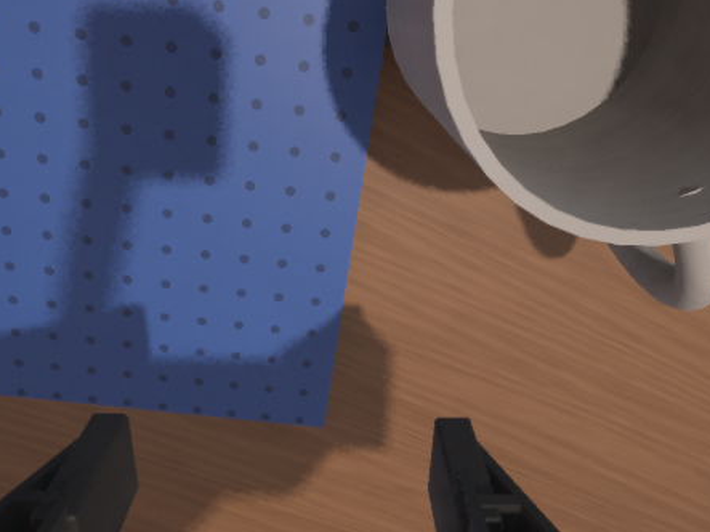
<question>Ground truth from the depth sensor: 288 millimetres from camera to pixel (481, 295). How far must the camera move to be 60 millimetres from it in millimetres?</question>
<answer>That comes to 228 millimetres.</answer>
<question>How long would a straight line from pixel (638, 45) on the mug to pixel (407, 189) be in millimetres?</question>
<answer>Straight line: 109 millimetres.</answer>
